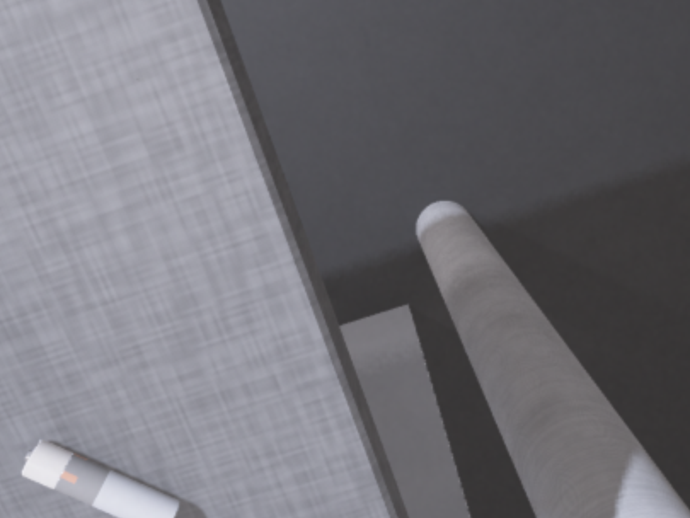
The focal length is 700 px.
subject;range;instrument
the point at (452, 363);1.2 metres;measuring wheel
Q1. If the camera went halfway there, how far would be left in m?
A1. 0.6 metres

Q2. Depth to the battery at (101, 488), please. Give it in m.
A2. 0.2 metres

